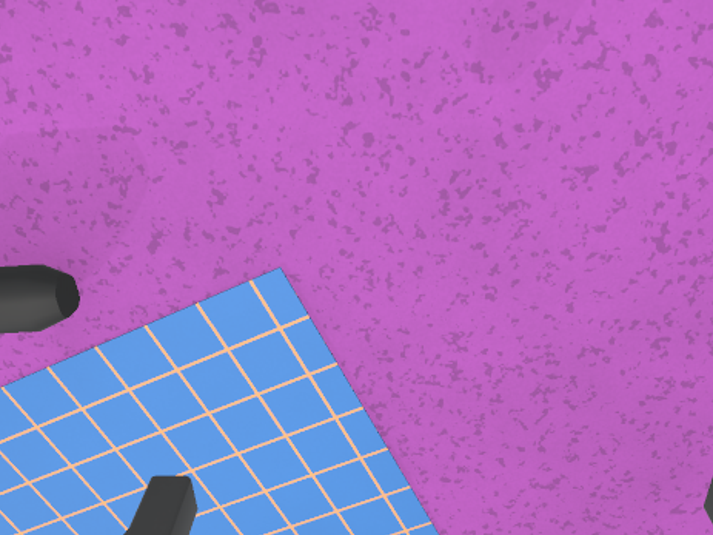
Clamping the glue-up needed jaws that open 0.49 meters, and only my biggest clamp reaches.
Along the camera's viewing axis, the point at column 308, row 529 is 0.17 meters out.
